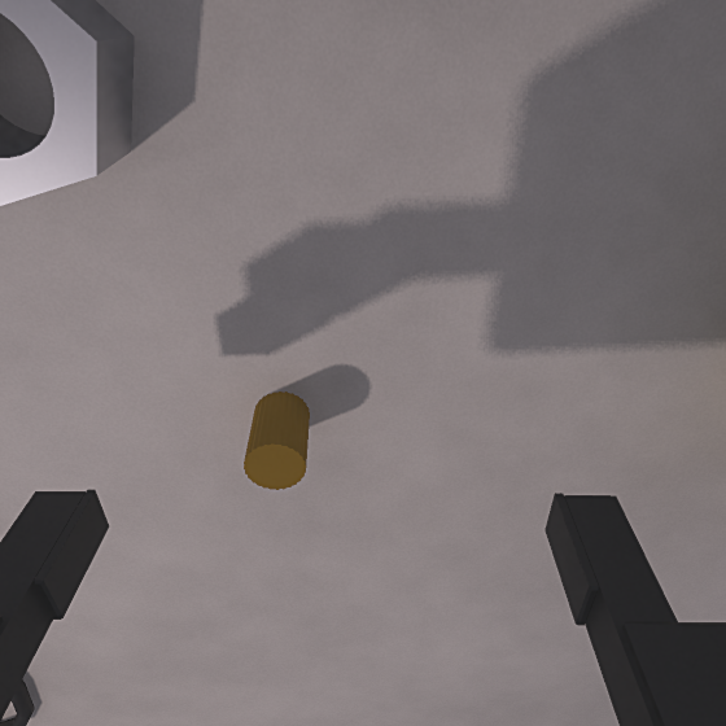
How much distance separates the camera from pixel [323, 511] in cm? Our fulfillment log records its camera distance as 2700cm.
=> I think there's been a mix-up: it looks like 18.2cm, not 2700cm.
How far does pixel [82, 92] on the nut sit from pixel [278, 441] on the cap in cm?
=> roughly 8.3cm
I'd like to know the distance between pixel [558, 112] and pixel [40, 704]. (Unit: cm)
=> roughly 30.2cm
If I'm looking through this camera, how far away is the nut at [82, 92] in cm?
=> roughly 9.4cm
